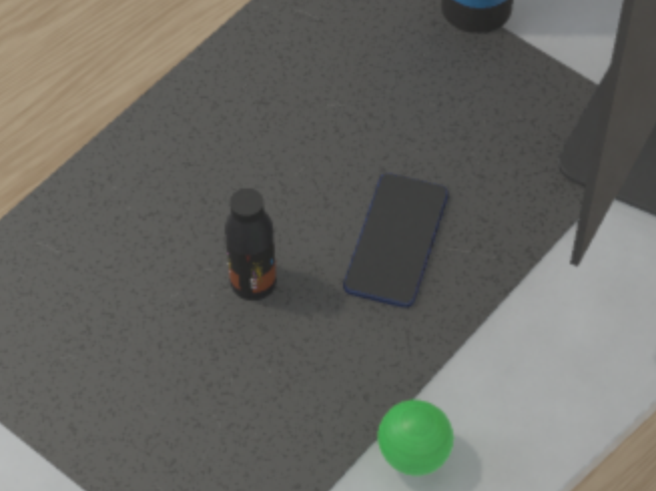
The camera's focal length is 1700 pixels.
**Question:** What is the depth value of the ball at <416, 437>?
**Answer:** 145 cm

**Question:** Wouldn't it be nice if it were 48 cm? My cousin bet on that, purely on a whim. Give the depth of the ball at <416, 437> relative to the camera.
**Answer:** 145 cm

